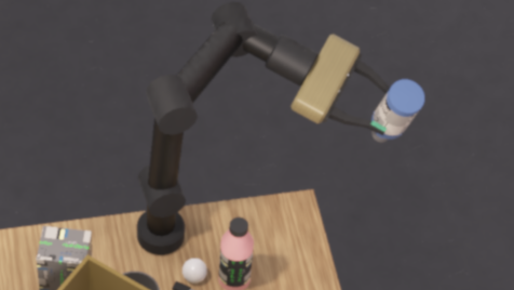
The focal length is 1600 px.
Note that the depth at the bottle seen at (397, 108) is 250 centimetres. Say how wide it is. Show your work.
Distance = 250.0 cm, as given
Opposite edges: (381, 101), (410, 121)
Span in pixels = √((410 - 381)² + (121 - 101)²) = 35 px
Physical span = distance × span in pixels / focal length = 250.0 × 35 / 1600 = 5.5 cm
